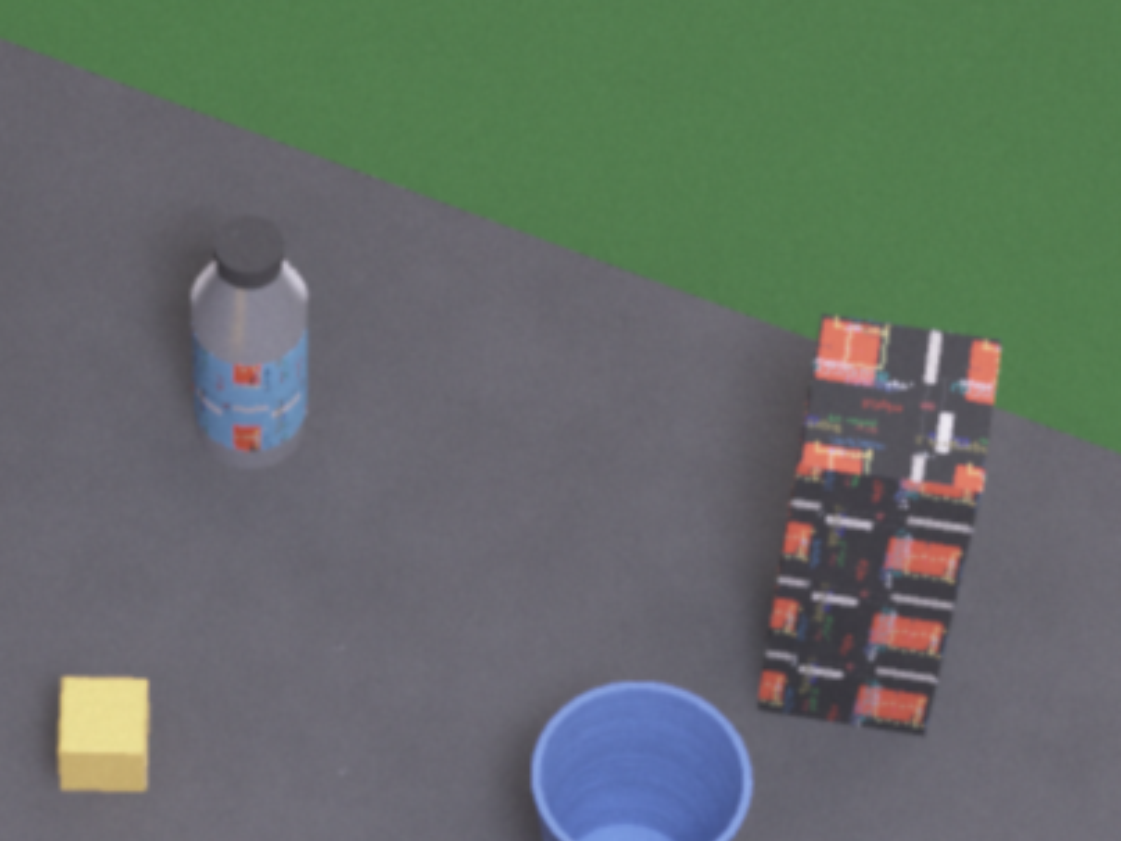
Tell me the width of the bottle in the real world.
About 0.05 meters.
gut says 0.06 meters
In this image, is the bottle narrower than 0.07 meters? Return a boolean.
True
